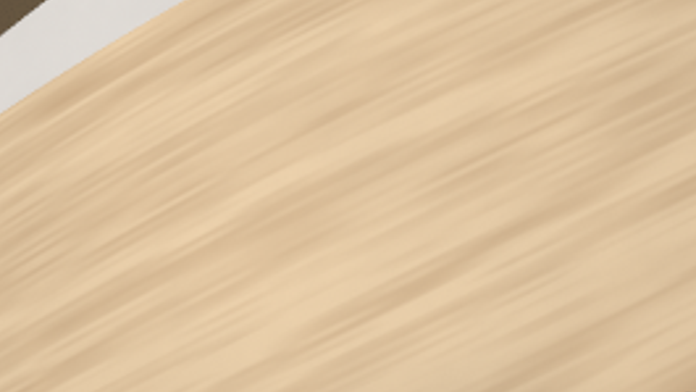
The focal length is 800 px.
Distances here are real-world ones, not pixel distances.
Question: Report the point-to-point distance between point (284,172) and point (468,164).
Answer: 61 mm

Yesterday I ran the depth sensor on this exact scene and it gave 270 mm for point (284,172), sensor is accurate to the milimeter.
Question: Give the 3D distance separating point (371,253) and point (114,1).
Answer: 150 mm

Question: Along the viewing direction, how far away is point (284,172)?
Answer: 270 mm

